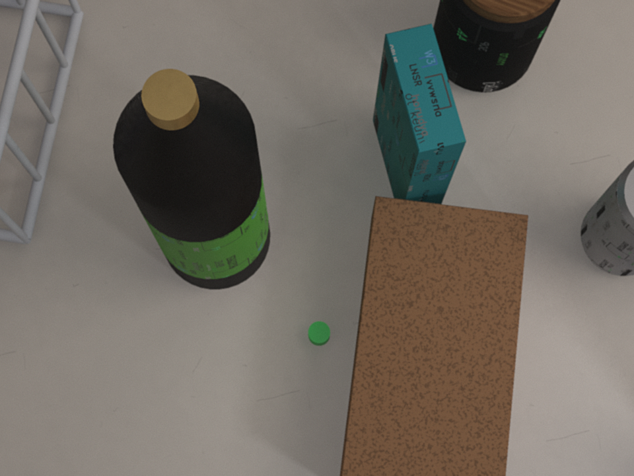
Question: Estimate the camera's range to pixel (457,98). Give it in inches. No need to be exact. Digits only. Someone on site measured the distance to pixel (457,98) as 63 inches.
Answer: 63

